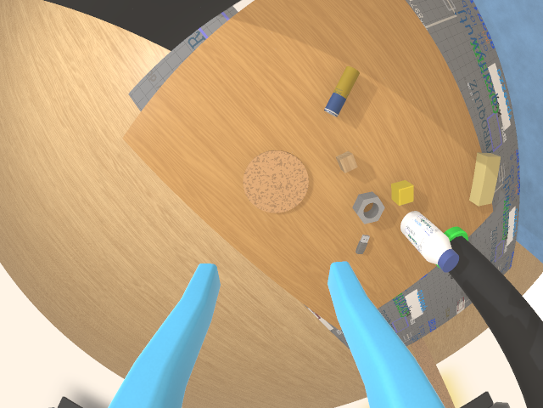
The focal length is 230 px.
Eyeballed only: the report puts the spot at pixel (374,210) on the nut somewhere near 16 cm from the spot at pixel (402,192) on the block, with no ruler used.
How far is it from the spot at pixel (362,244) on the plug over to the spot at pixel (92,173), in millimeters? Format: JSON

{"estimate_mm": 1515}

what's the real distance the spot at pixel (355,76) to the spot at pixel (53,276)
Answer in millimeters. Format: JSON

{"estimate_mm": 2930}

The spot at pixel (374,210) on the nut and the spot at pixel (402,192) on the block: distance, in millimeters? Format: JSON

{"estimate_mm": 50}

